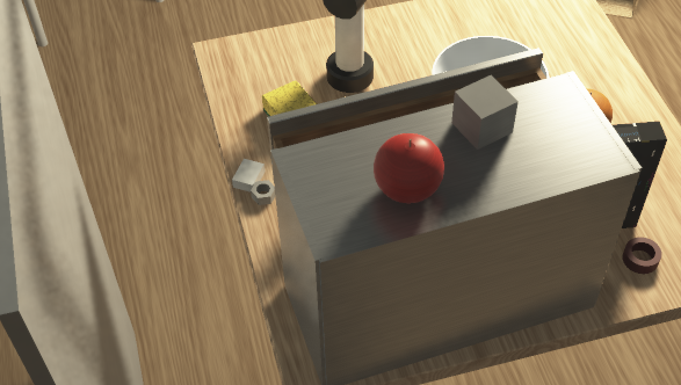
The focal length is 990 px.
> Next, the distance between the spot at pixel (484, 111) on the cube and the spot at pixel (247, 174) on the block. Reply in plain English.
I get 47.2 centimeters.
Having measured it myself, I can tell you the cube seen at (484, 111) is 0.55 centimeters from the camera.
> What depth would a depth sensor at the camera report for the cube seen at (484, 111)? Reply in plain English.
0.55 centimeters can't be right. It looks like about 111 centimeters.
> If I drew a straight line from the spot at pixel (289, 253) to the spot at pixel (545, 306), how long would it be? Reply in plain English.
Roughly 34.4 centimeters in a straight line.
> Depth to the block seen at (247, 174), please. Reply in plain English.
Close to 147 centimeters.
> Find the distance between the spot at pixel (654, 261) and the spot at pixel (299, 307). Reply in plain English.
Roughly 49.4 centimeters in a straight line.
